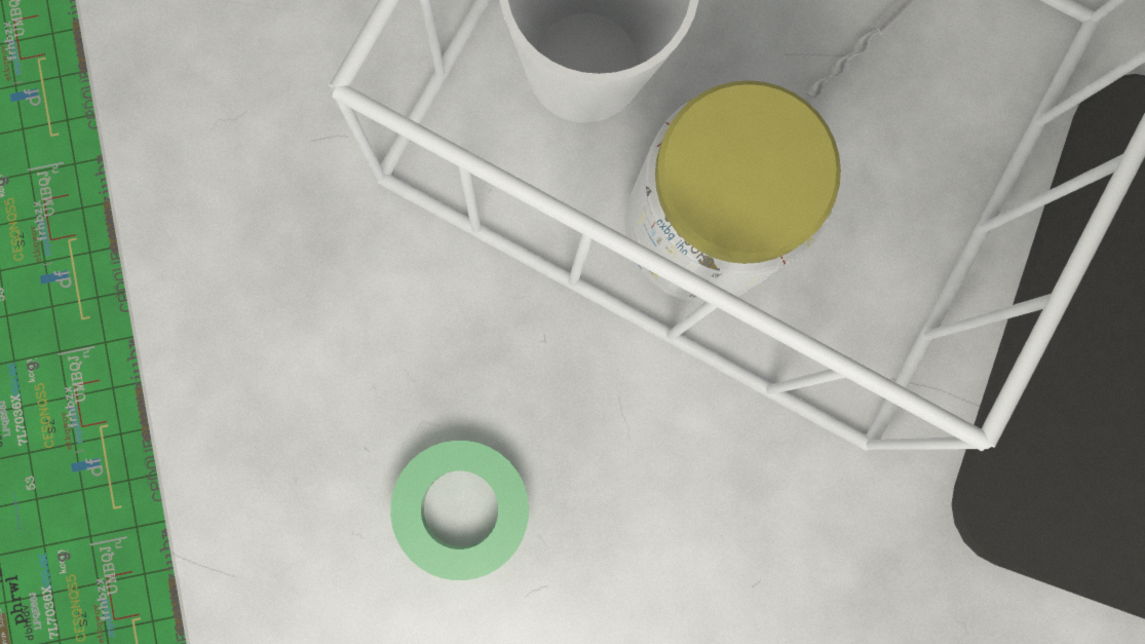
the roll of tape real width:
5.7 cm
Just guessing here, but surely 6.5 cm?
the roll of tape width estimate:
5.7 cm
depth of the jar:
47.4 cm
